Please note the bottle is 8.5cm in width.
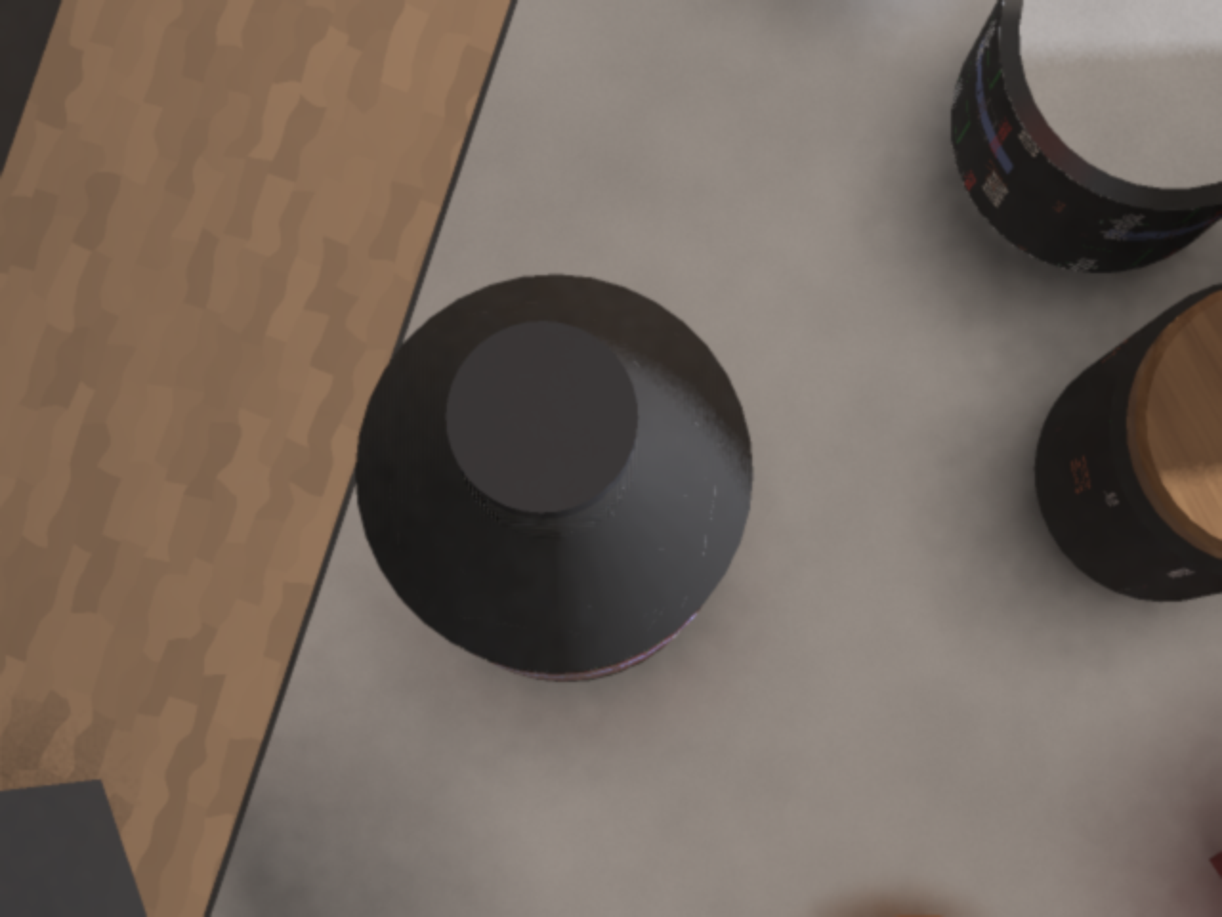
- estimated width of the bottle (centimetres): 8.5
